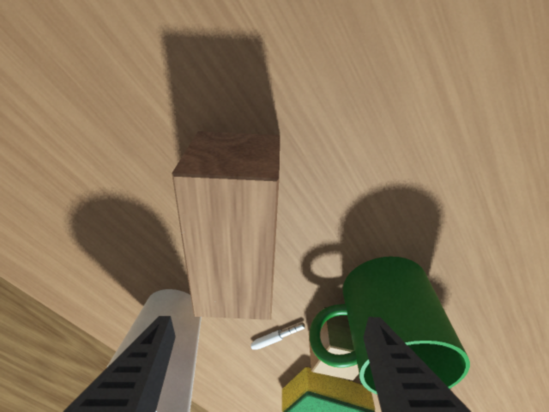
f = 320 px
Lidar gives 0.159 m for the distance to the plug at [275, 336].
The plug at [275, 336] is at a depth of 0.159 m.
